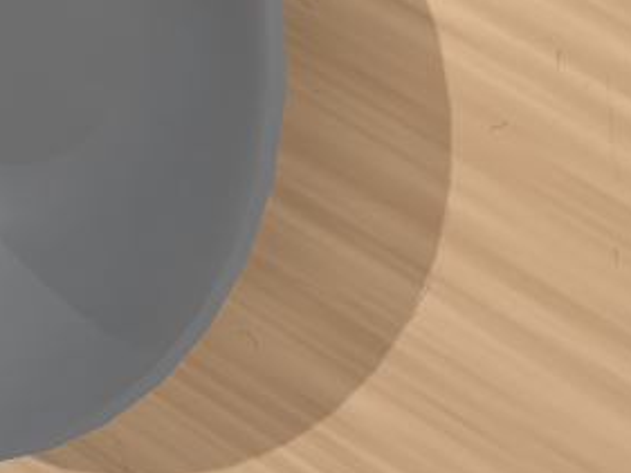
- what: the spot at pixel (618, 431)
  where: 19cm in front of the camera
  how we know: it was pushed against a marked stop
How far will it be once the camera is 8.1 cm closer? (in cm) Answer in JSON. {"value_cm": 10.9}
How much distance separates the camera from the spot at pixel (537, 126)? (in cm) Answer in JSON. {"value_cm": 17.6}
